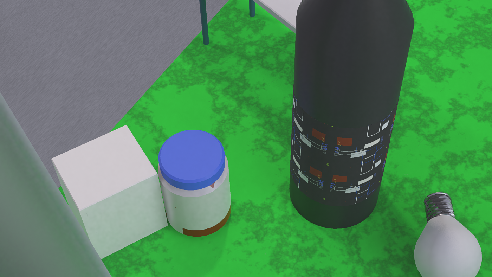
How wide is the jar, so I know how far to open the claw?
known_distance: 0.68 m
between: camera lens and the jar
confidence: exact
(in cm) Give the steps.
Depth = 68.0 cm, as given
Endpoints: (160, 185), (229, 180)
Span in pixels = sqrt((229 - 160)^2 + (185 - 180)^2) = 69 px
Focal length ≈ 760 px
True span = depth * span in pixels / focal length = 68.0 * 69 / 760 = 6.2 cm
